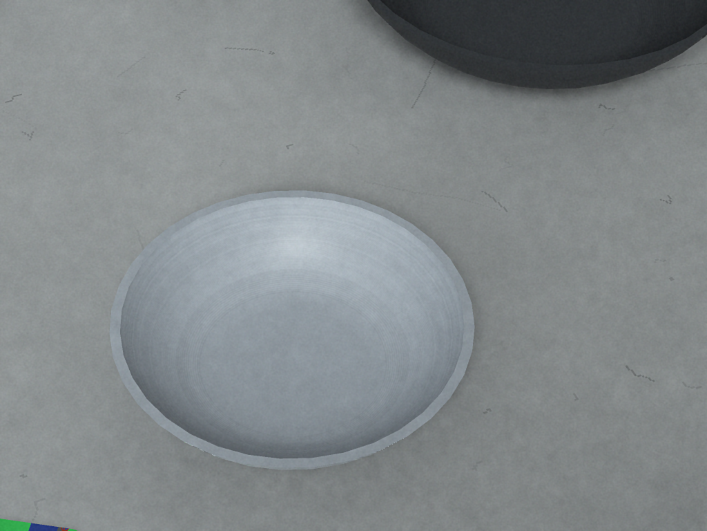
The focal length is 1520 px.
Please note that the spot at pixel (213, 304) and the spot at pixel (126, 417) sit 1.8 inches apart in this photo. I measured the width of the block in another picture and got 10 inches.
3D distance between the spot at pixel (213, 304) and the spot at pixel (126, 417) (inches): 1.8
